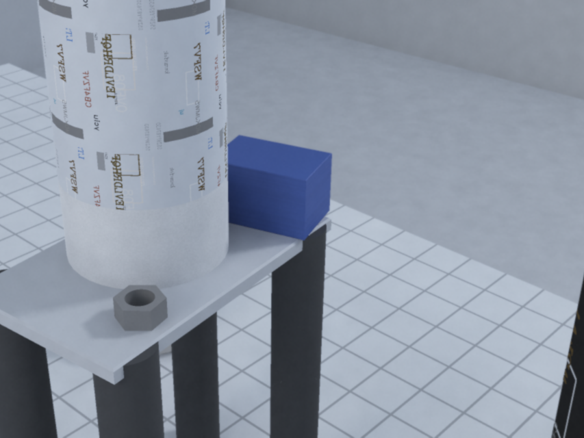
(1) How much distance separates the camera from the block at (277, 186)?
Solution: 0.443 metres.
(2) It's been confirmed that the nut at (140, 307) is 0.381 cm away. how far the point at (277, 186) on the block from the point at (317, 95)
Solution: 2.777 metres.
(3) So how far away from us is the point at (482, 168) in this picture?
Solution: 2.712 metres.
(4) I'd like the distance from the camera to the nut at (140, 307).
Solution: Roughly 0.381 metres. The 0.381 cm figure must have the wrong number or unit.
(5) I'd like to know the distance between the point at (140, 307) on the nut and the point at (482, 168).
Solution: 2.418 metres.
